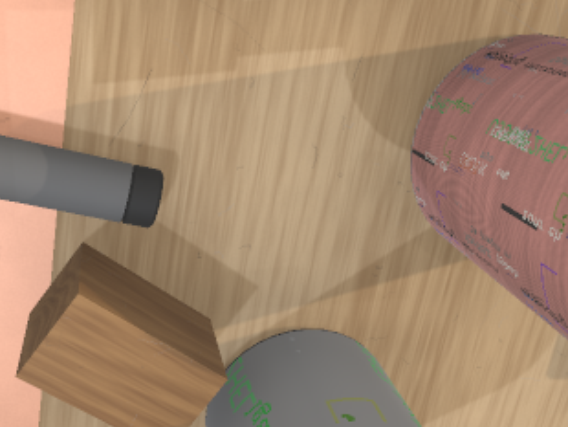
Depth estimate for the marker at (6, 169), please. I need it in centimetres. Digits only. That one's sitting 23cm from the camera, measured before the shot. 23
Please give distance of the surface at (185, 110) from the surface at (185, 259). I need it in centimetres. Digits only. 6.1
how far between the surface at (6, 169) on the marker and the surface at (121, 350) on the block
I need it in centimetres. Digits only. 7.3
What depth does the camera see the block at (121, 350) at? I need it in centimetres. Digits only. 23.6
